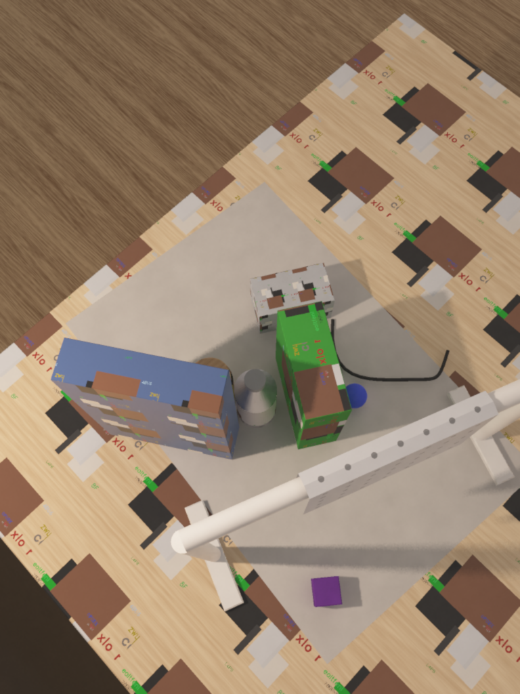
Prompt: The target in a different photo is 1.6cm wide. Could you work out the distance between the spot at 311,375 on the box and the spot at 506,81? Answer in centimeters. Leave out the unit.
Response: 191.3

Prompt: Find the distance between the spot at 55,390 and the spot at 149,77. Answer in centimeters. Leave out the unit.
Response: 161.8

